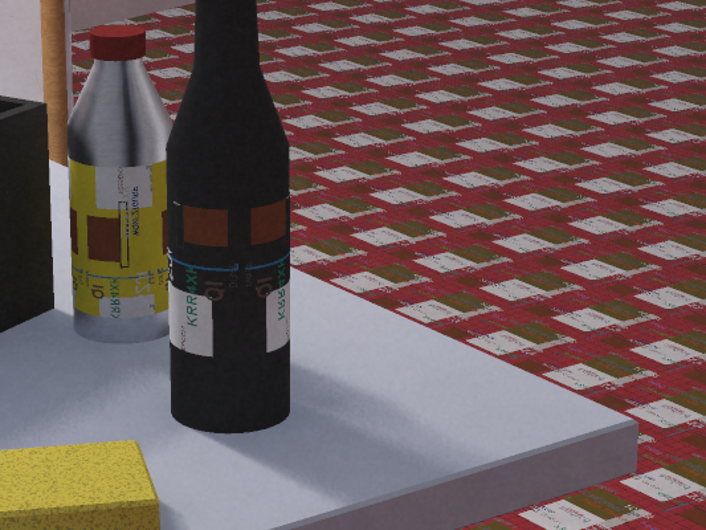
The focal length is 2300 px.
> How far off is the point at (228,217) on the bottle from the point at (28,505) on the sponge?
183mm.
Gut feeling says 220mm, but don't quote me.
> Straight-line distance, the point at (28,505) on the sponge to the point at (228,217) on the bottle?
183mm.
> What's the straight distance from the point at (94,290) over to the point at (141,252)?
34mm.
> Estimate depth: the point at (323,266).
3915mm.
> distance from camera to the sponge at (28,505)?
985mm.
